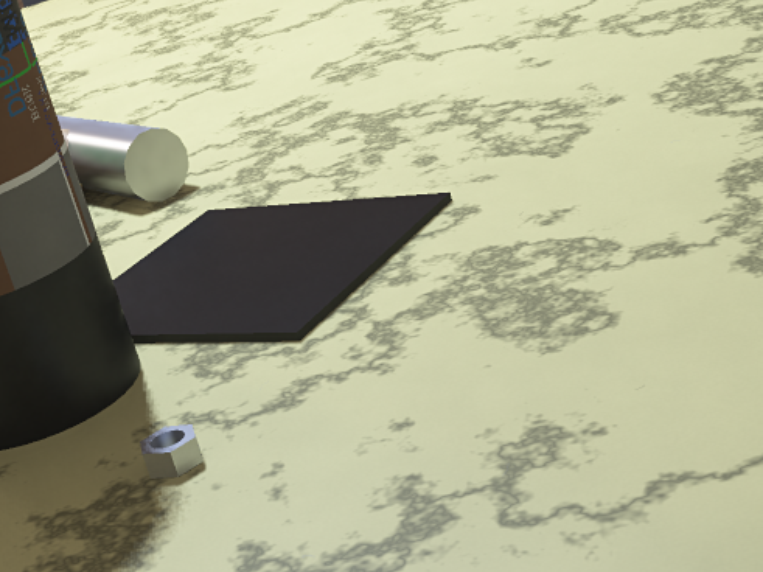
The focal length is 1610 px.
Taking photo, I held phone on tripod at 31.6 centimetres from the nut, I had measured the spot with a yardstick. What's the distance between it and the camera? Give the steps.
Distance from the camera = 31.6 cm (given)
Answer: 31.6 cm
